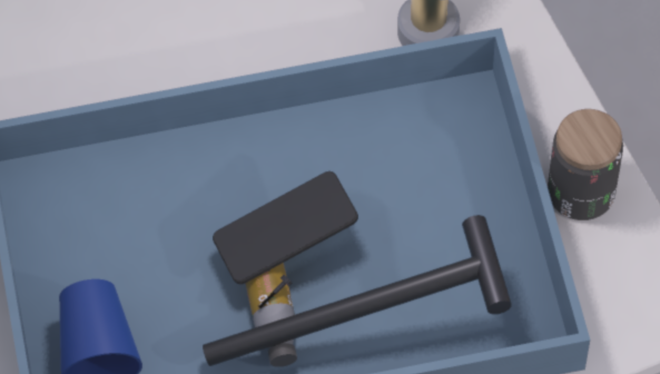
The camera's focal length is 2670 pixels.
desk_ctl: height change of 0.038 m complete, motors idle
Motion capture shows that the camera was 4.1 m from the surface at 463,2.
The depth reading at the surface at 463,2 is 4.1 m.
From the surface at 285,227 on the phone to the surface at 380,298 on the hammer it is 0.2 m.
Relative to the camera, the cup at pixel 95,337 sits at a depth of 3.7 m.
